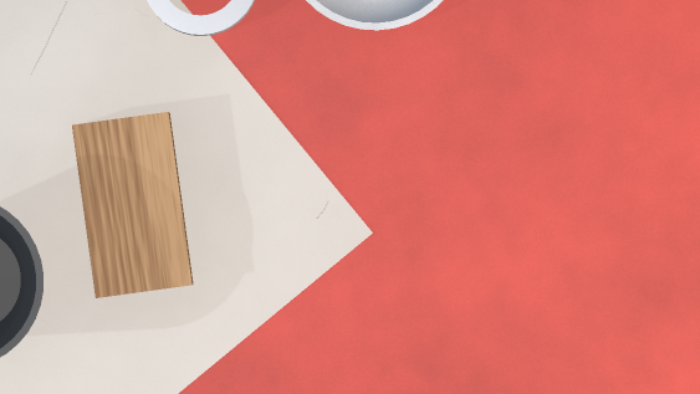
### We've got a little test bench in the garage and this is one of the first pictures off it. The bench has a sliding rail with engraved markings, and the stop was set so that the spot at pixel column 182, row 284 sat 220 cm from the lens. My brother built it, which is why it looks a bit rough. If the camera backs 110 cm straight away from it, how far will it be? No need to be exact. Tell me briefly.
It works out to 330 cm.

